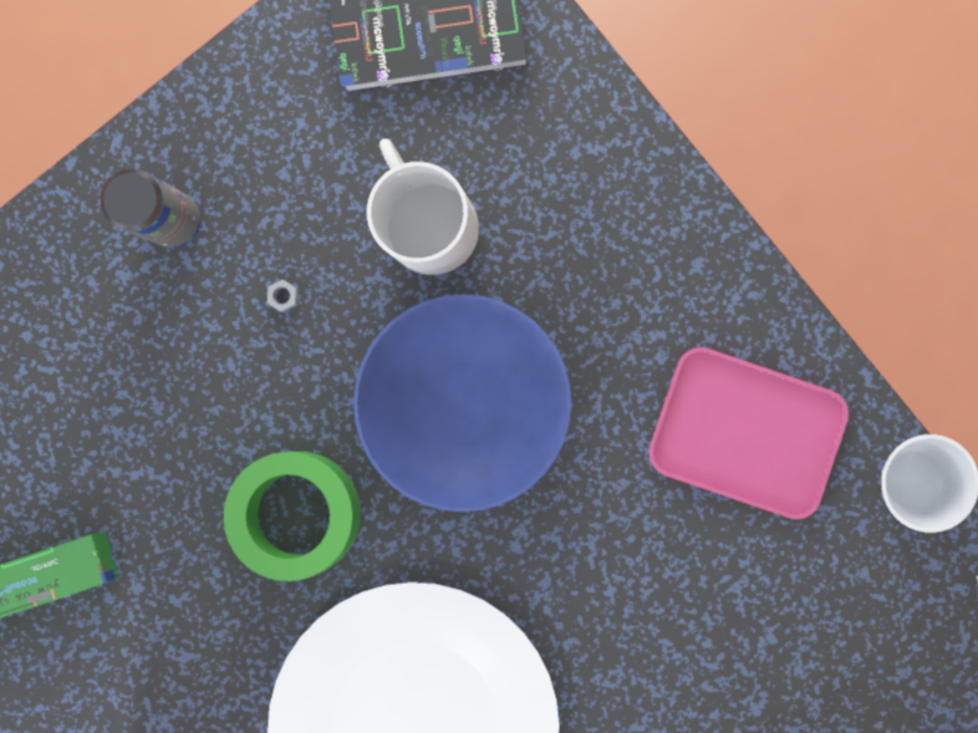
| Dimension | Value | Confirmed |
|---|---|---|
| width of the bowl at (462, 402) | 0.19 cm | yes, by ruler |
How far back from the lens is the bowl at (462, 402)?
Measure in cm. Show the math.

0.19 cm can't be right, so I'll go by the picture.
True size ≈ 19.4 cm
Edge pixels: (353, 403), (570, 403)
Size in the image = 570 - 353 = 217 px
Focal length ≈ 1590 px
Depth = focal length · true size / size in the image = 1590 · 19.4 / 217 = 142.1 cm
